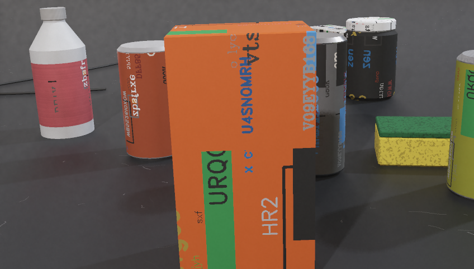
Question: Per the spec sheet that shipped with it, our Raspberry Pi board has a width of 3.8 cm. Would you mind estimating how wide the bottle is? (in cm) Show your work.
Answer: Depth ≈ 69.0 cm
Endpoints: (32, 75), (87, 69)
Span in pixels = √((87 − 32)² + (75 − 69)²) = 55 px
Focal length ≈ 560 px
Physical span = depth × span in pixels ÷ focal length = 69.0 × 55 ÷ 560 = 6.8 cm
